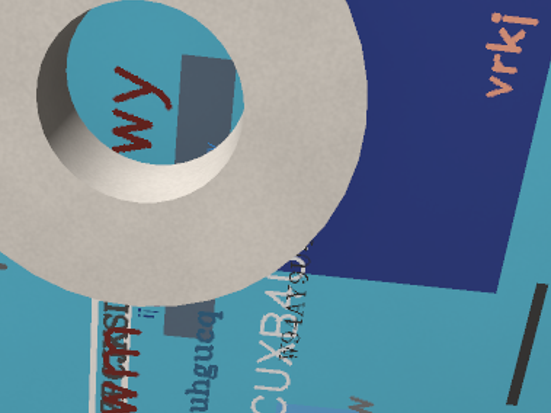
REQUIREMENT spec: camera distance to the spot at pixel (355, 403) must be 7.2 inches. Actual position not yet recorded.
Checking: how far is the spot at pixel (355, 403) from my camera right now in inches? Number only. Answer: 6.8
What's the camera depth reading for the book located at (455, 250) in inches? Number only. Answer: 6.2
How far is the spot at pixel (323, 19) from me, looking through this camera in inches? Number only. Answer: 4.9
